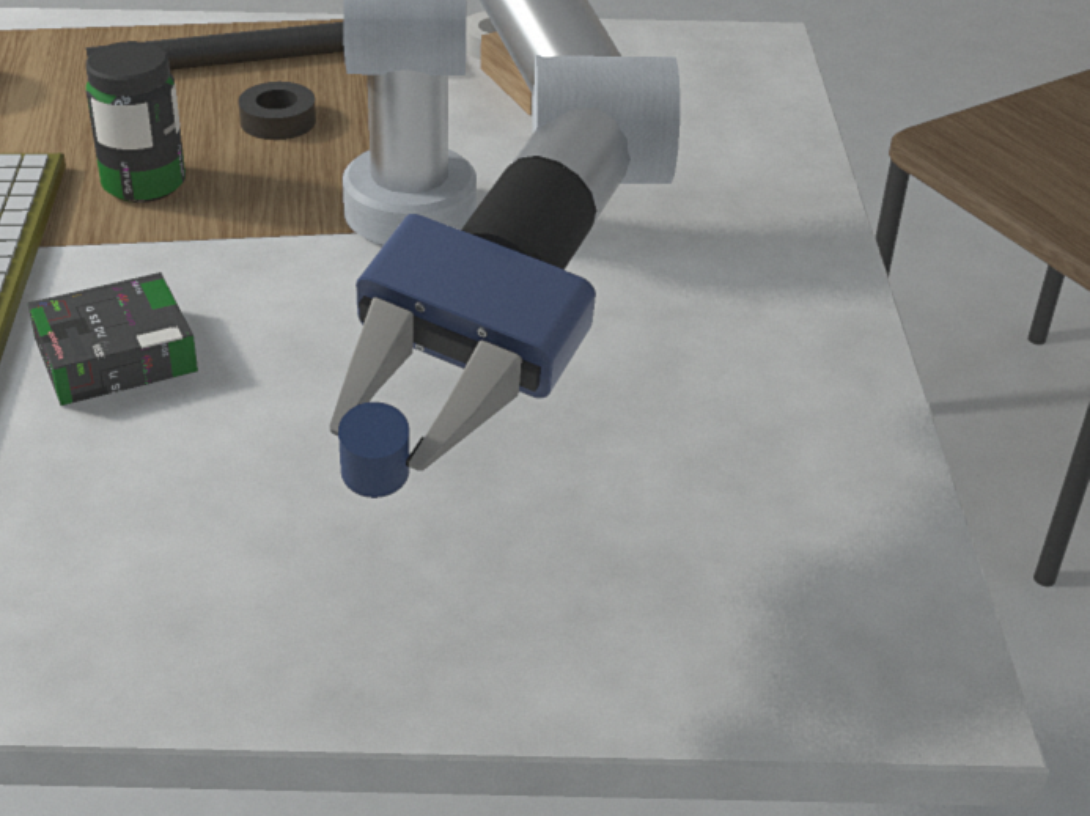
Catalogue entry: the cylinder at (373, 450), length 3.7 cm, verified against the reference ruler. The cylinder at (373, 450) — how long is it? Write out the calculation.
Actual size: about 3.7 cm (given)
No estimate is needed, so the answer is 3.7 cm.
